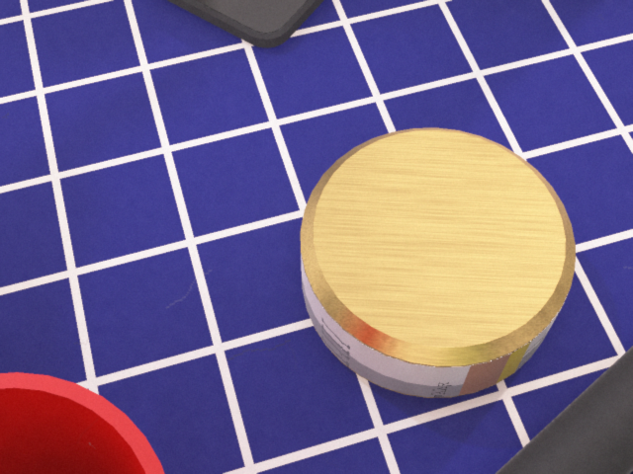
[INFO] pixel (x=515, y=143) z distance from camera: 32.2cm
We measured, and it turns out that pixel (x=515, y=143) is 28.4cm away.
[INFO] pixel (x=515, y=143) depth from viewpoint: 28.4cm
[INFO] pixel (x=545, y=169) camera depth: 27.9cm
